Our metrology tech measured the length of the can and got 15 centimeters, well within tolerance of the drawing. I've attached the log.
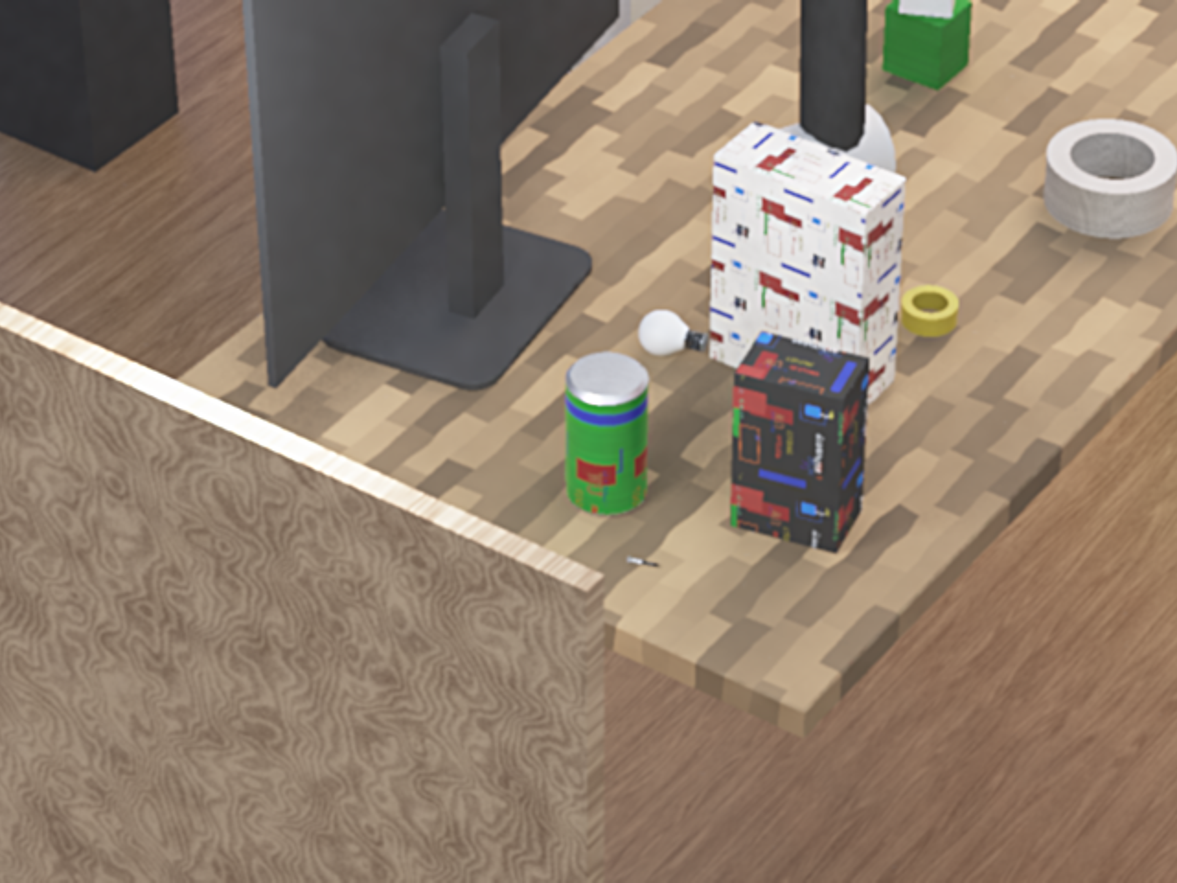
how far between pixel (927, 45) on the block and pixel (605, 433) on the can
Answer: I get 79 centimeters.
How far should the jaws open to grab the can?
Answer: 7 centimeters wide.
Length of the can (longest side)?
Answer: The answer is 15 centimeters.
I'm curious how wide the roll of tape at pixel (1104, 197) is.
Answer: 13 centimeters wide.
